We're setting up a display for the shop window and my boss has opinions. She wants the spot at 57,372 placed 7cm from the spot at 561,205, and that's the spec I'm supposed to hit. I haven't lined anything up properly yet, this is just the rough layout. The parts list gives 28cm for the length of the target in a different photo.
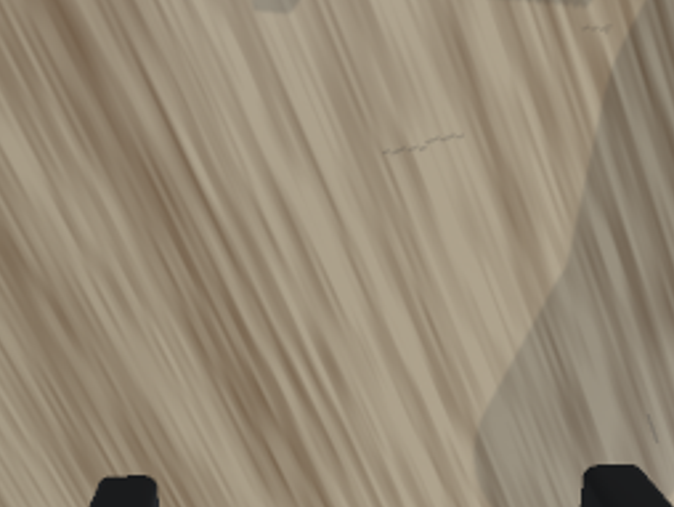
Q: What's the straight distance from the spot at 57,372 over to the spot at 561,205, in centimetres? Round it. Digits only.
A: 8
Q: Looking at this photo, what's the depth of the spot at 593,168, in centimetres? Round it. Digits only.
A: 14
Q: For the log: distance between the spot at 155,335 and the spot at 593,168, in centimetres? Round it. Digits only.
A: 7
